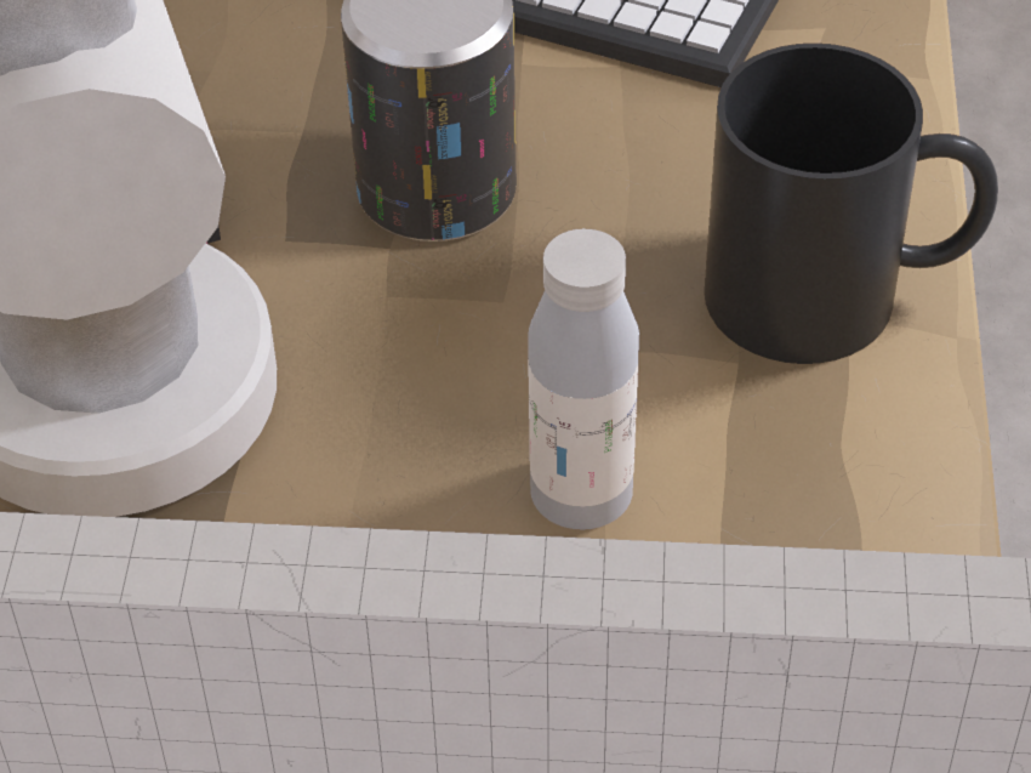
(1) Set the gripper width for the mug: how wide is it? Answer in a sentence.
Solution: The mug measures 13.2 cm across.
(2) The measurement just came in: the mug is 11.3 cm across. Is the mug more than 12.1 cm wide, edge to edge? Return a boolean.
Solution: false
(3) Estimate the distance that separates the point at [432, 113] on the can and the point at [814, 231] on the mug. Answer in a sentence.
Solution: Going straight from the point at [432, 113] on the can to the point at [814, 231] on the mug covers 14.8 cm.
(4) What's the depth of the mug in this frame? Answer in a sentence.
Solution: The distance from the camera to the mug is 77 cm.
